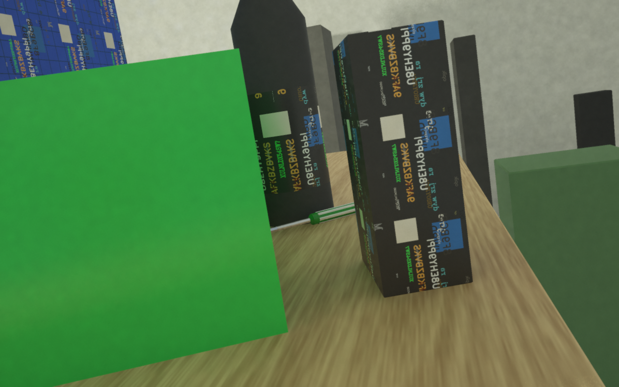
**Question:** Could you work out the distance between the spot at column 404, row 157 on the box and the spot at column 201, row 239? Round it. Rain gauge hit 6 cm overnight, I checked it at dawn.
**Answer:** 14 cm

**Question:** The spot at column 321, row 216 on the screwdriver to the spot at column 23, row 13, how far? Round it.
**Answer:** 90 cm

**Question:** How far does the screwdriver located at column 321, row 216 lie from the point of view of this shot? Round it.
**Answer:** 60 cm

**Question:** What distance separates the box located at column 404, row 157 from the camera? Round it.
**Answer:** 34 cm

